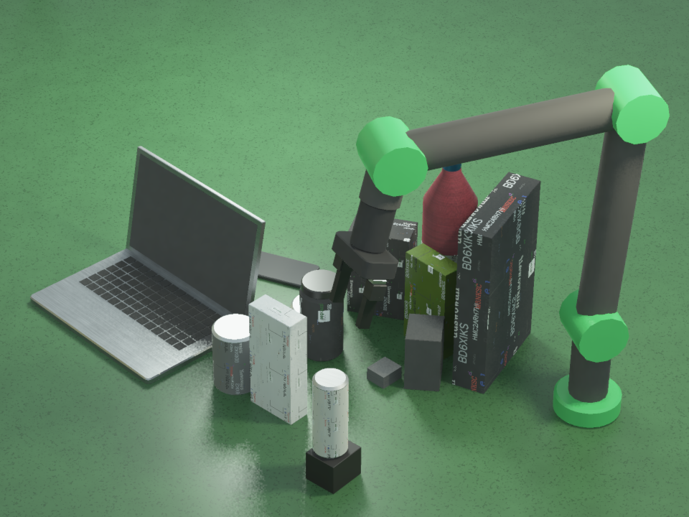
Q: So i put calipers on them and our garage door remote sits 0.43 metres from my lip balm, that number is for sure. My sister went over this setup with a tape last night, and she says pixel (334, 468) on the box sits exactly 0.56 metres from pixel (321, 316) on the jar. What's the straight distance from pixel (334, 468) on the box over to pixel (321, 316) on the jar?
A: 0.56 metres
